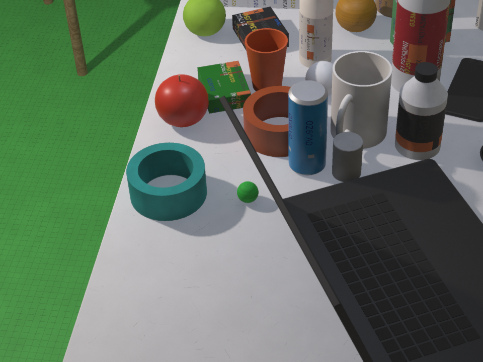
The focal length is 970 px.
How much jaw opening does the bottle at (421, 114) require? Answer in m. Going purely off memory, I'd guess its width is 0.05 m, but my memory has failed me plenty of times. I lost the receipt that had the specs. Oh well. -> 0.06 m
